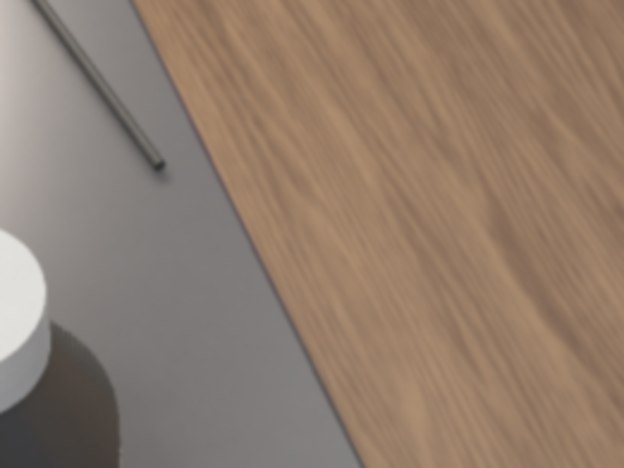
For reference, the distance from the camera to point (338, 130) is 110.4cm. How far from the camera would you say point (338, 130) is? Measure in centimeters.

110.4 cm

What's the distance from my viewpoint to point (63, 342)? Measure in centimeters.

23.3 cm

